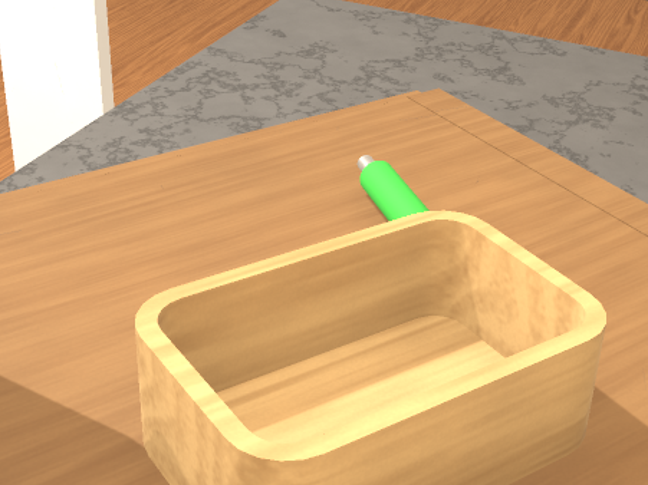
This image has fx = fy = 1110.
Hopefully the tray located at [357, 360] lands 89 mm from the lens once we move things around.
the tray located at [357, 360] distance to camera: 276 mm
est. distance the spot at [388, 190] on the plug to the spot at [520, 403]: 119 mm
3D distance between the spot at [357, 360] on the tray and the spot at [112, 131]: 823 mm
